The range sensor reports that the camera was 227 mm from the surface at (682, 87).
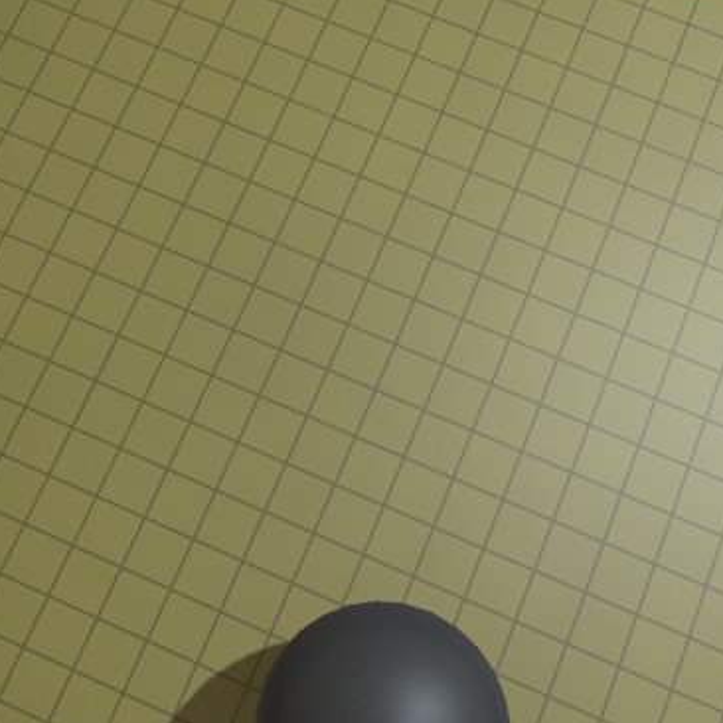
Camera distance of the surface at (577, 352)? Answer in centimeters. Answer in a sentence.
The surface at (577, 352) has a depth from the camera of 20.8 centimetres.
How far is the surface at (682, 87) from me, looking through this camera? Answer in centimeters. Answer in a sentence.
The depth of the surface at (682, 87) is 22.7 centimetres.
